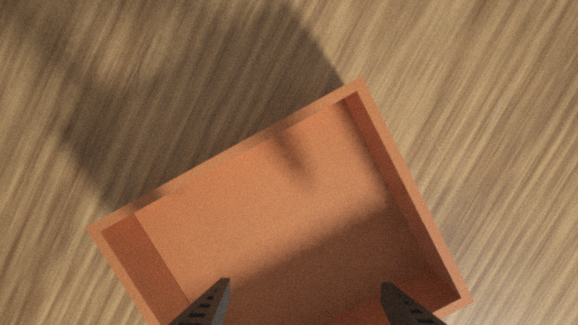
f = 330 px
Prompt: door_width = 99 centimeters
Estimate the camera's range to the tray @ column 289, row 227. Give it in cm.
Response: 17.1 centimeters.

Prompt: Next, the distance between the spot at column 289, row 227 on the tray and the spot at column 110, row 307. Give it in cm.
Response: 10.5 centimeters.

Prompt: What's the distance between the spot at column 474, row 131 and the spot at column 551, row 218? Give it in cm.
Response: 6.5 centimeters.

